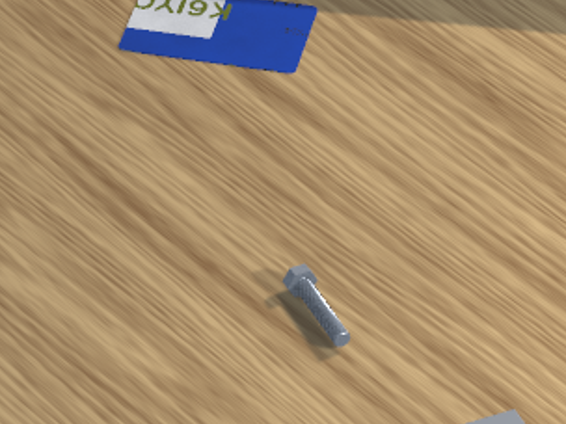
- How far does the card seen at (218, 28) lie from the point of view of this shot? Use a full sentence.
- Along the camera's viewing axis, the card seen at (218, 28) is 1.59 m out.
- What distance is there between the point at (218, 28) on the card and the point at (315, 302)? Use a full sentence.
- The segment joining the point at (218, 28) on the card and the point at (315, 302) has a length of 0.21 m.
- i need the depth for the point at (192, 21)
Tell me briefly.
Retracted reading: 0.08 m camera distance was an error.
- The depth of the point at (192, 21) is 1.6 m.
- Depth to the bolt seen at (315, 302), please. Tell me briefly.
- The bolt seen at (315, 302) sits 1.43 m from the camera.
